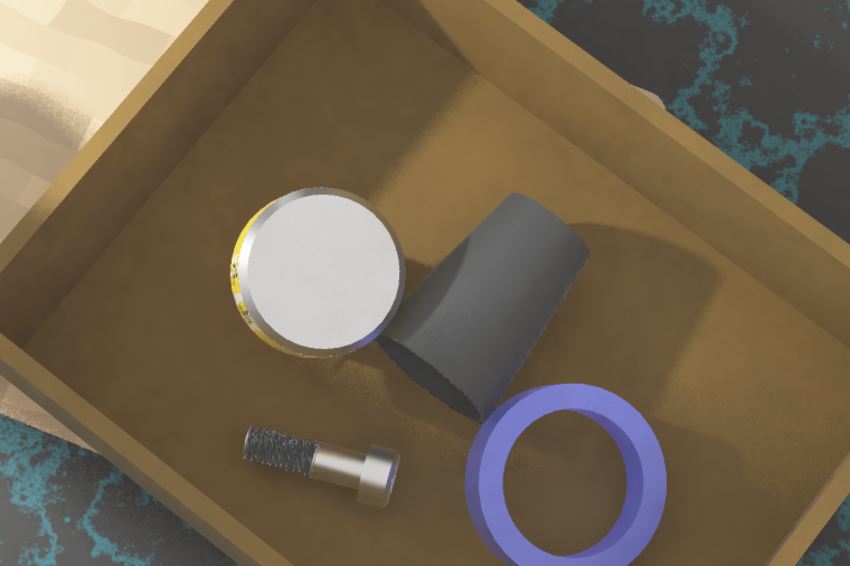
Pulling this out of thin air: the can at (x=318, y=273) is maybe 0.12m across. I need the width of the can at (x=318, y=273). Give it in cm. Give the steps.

Depth: about 121.1 cm
Edge pixels: (240, 312), (395, 235)
Span in pixels = sqrt((395 - 240)^2 + (312 - 235)^2) = 173 px
Focal length: about 2430 px
Actual span = depth * span in pixels / focal length = 121.1 * 173 / 2430 = 8.6 cm
